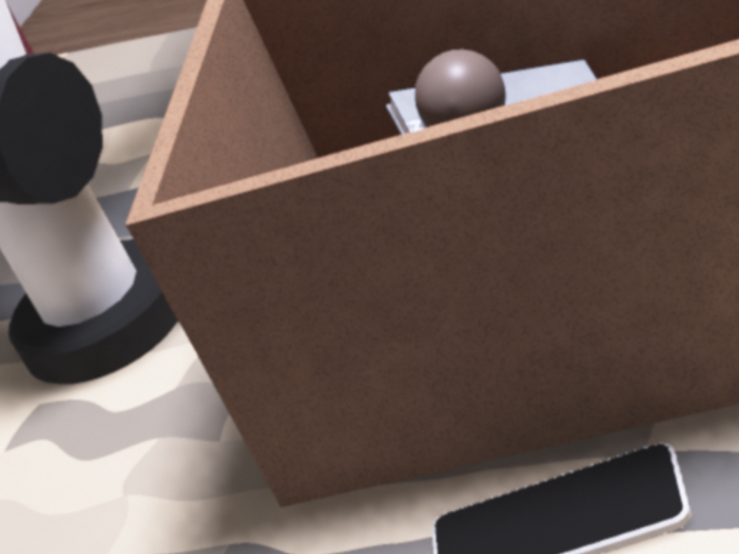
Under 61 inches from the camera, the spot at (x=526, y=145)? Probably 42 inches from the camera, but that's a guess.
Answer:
Yes
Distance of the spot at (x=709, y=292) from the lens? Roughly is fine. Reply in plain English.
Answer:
45 inches.
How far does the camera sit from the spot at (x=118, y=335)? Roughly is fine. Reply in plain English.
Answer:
It's roughly 57 inches from the lens.
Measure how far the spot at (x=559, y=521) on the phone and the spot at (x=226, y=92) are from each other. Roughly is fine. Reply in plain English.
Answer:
About 14 inches, straight-line.
